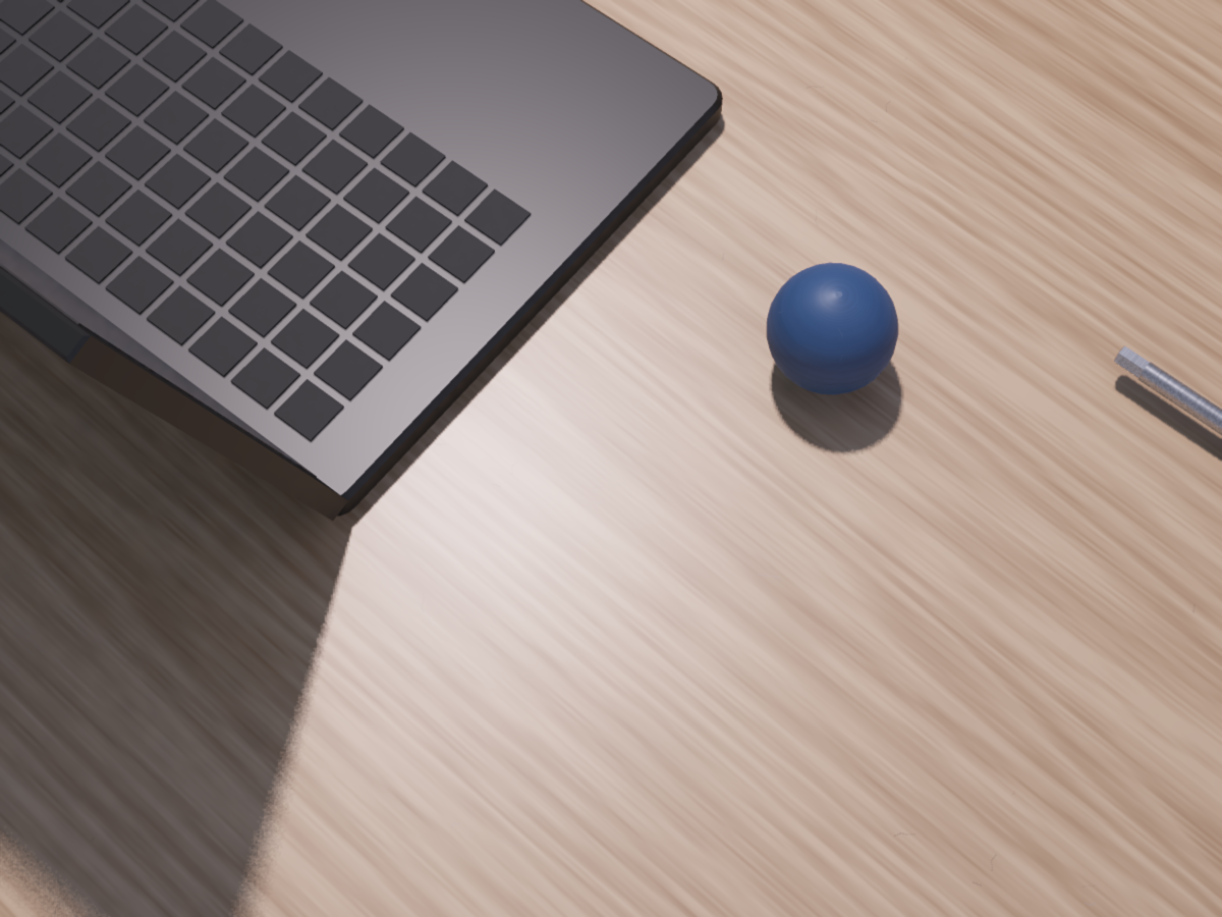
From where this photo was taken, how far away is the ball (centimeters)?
About 63.7 centimeters
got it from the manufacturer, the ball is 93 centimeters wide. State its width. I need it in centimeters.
That 93 centimeters doesn't fit this picture. I'd estimate 4.2 centimeters.
